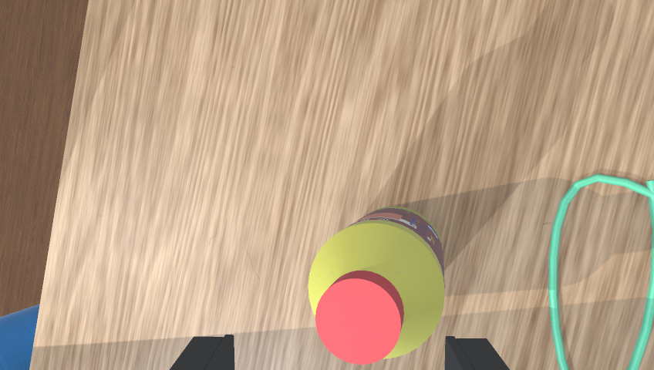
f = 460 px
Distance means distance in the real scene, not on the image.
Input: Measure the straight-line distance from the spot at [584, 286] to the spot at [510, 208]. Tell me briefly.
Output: Just about 0.059 m.
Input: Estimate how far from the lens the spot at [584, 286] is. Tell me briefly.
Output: The depth is 0.26 m.
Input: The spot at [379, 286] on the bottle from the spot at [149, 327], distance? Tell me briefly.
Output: 0.239 m or so.
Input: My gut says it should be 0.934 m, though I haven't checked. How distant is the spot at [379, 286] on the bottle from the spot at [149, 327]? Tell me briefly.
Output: Close to 0.239 m.
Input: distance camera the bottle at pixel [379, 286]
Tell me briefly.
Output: The bottle at pixel [379, 286] sits about 0.155 m away.
